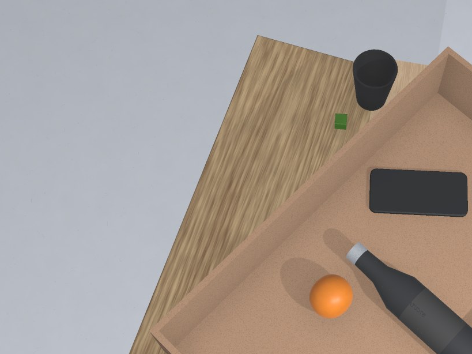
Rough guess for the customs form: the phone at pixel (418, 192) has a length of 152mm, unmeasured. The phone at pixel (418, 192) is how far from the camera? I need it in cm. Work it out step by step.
True size ≈ 15.0 cm
Edge pixels: (369, 190), (467, 195)
Size in pixels = √((467 − 369)² + (195 − 190)²) = 98 px
Focal length ≈ 840 px
Distance from the camera = focal length × true size ÷ size in pixels = 840 × 15.0 ÷ 98 = 128.6 cm
